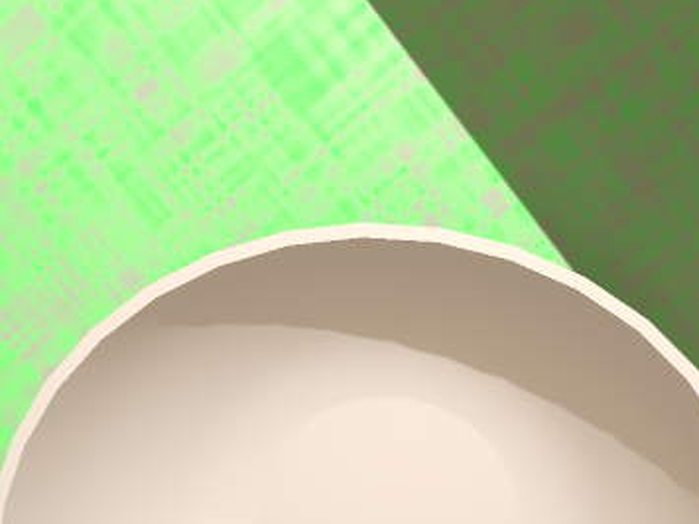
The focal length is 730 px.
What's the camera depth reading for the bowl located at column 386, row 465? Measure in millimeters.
The depth is 206 millimetres.

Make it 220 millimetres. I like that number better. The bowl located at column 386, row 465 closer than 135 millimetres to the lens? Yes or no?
no

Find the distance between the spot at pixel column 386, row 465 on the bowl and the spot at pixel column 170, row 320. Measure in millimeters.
approx 77 millimetres

